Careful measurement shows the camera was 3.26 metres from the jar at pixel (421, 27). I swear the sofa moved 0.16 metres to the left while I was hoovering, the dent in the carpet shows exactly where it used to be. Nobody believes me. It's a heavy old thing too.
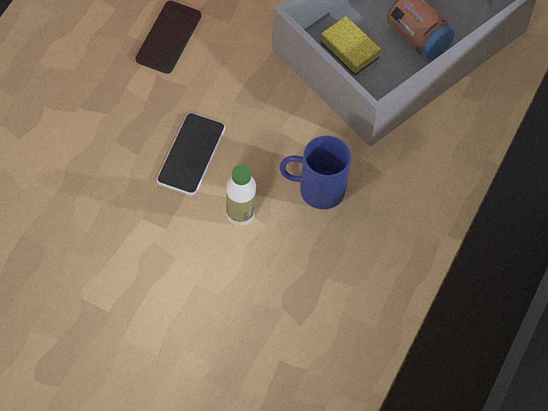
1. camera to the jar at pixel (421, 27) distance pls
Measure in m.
3.26 metres
